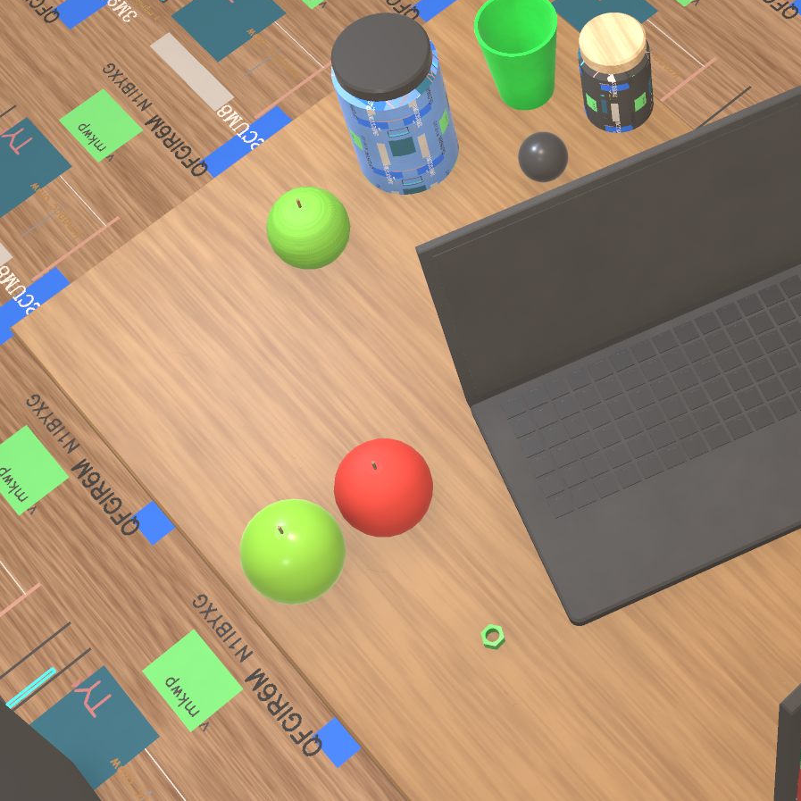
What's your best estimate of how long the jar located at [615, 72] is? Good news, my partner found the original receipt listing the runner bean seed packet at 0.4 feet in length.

0.3 feet.

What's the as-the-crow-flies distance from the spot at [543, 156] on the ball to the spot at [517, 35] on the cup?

0.4 feet.

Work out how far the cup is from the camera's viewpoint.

5.1 feet.

